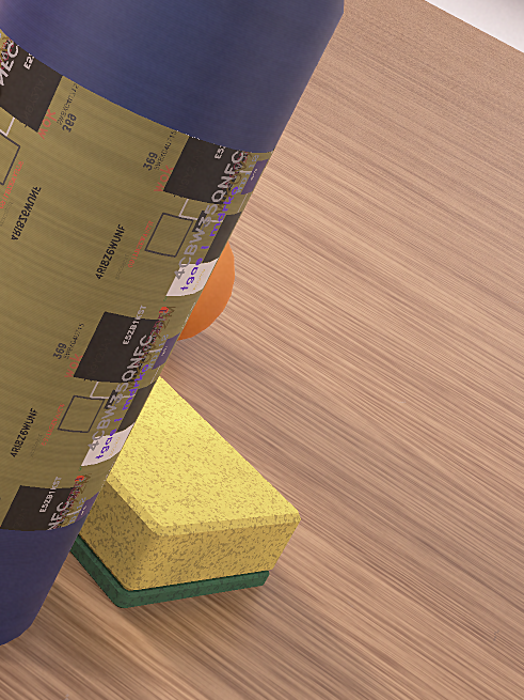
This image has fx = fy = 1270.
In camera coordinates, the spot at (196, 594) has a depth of 16 inches.
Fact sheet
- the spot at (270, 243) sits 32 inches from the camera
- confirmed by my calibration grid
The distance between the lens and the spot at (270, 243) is 32 inches.
